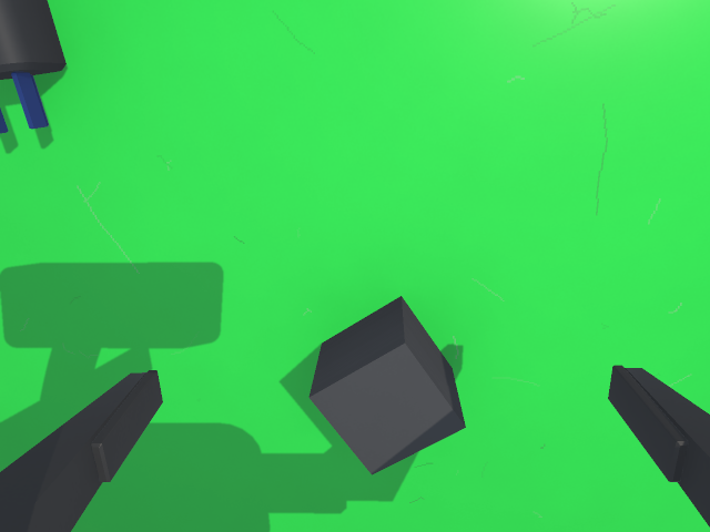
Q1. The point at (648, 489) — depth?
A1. 21.3 cm

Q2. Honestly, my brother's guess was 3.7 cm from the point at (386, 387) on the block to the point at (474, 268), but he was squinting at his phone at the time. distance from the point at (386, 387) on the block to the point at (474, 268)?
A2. 5.4 cm

